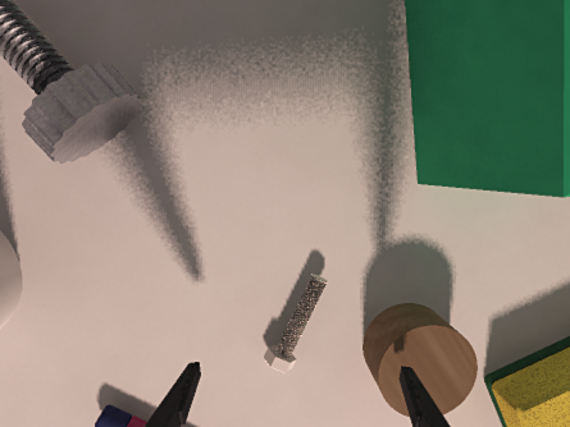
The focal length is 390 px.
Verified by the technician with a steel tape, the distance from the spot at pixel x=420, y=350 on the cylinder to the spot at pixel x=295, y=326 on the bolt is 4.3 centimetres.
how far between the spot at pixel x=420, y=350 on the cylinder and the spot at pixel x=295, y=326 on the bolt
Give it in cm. 4.3 centimetres
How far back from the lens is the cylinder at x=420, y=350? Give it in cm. 12.4 centimetres
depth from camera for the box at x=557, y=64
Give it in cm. 6.9 centimetres
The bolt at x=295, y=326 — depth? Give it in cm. 13.6 centimetres
